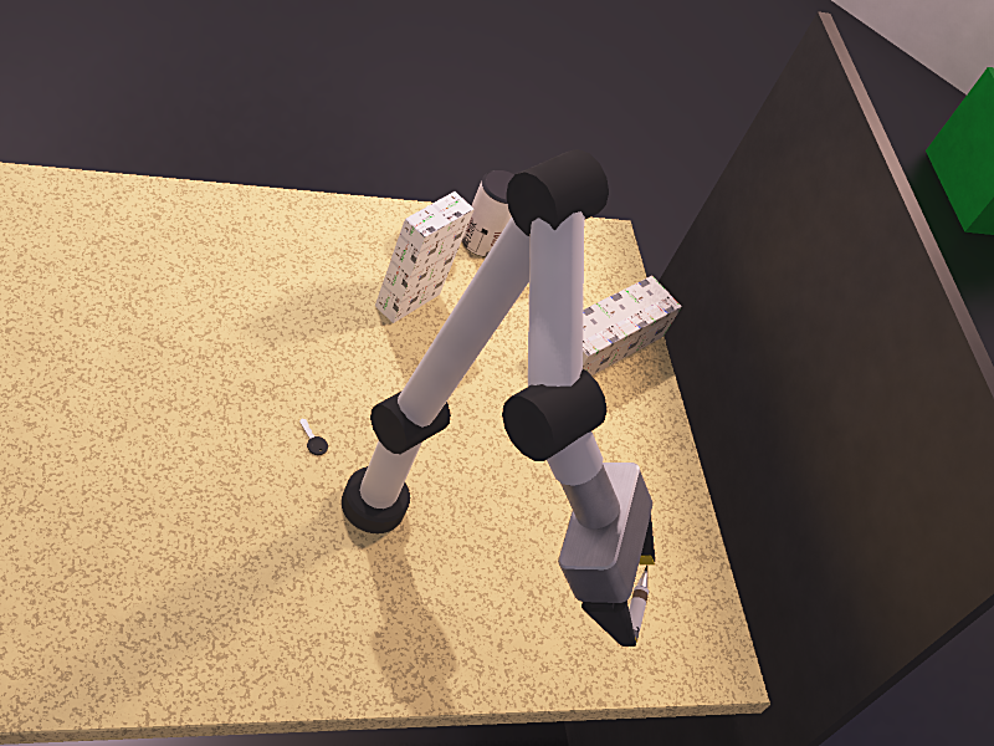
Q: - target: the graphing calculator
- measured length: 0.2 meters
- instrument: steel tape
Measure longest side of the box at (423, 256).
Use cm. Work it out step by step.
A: Distance ≈ 177.8 cm
Opposite edges: (397, 320), (447, 195)
Apparent span = √((447 − 397)² + (320 − 195)²) = 135 px
Focal length ≈ 1320 px
True span = distance × apparent span / focal length = 177.8 × 135 / 1320 = 18.2 cm
